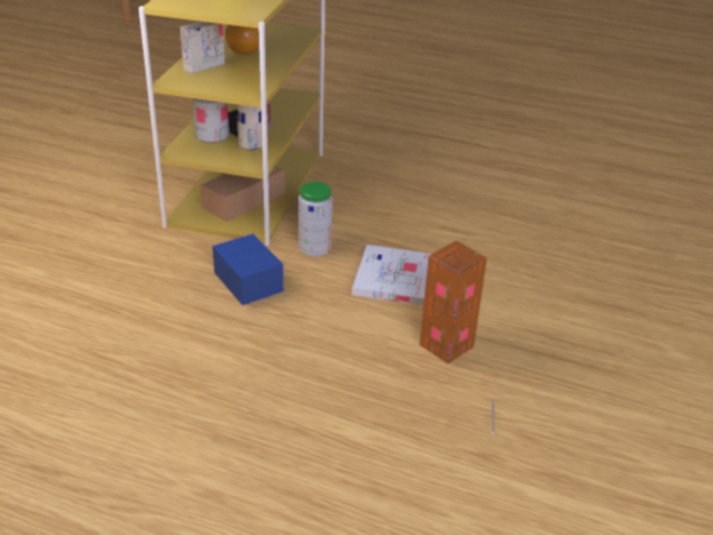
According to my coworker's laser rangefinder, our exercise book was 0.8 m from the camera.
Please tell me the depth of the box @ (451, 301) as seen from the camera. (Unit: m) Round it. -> ~1.5 m
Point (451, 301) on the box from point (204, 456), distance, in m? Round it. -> ~0.5 m
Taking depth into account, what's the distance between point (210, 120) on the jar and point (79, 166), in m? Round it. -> ~0.5 m
